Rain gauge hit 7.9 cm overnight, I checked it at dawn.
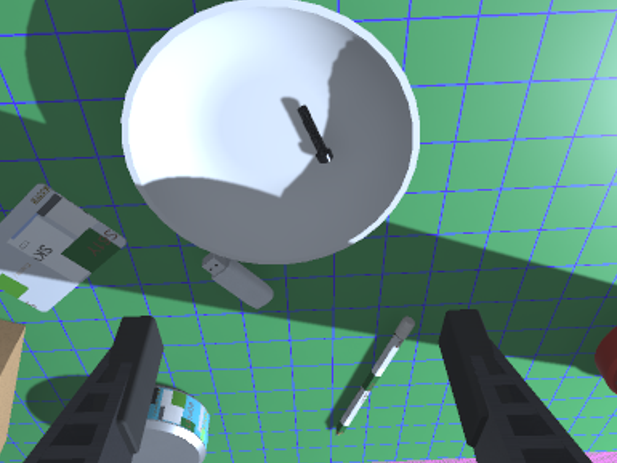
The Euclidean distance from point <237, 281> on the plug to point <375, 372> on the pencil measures 13 cm.
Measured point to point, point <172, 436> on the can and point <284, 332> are 11 cm apart.
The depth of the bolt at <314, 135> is 23 cm.
